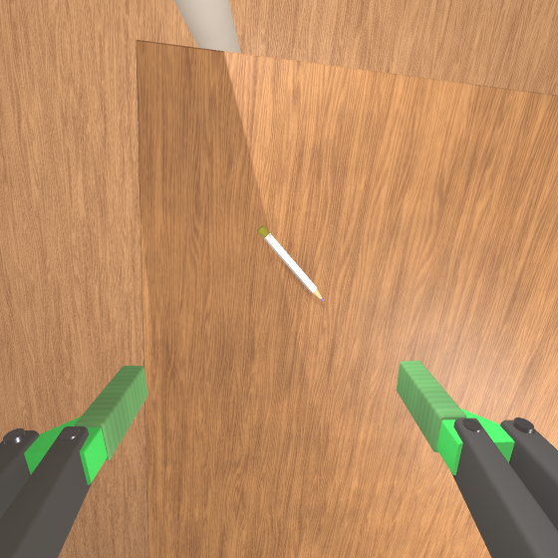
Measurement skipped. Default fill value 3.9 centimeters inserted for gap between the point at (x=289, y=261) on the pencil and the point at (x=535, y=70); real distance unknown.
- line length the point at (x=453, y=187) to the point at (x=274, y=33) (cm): 98.6
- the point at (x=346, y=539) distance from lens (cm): 54.4
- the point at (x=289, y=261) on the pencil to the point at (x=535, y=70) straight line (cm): 132.3
